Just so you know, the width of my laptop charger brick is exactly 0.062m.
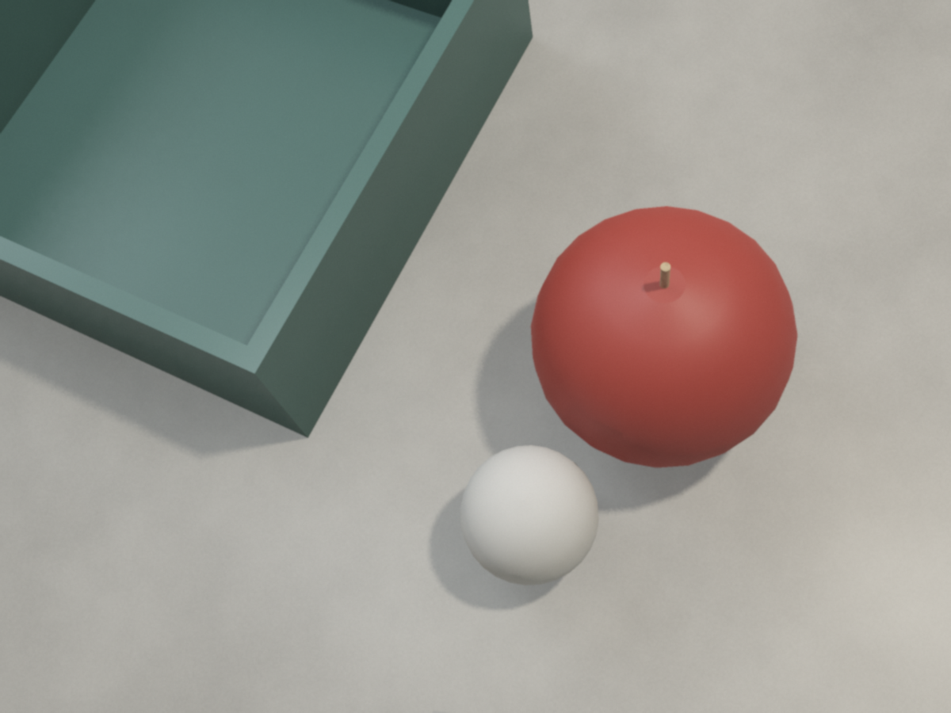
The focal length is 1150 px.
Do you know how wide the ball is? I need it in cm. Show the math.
Depth ≈ 32.1 cm
Edge pixels: (460, 519), (598, 511)
Size in pixels = √((598 - 460)² + (519 - 511)²) = 138 px
Physical size = depth · size in pixels / focal length = 32.1 · 138 / 1150 = 3.9 cm
